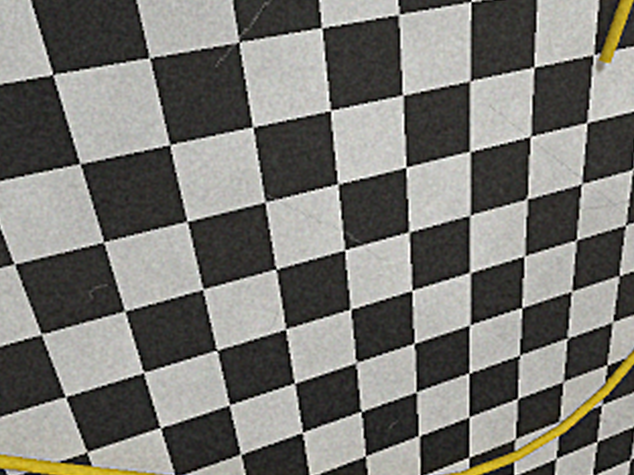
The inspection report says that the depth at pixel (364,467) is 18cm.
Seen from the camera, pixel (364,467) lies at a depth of 18cm.
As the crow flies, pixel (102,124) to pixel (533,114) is 9cm.
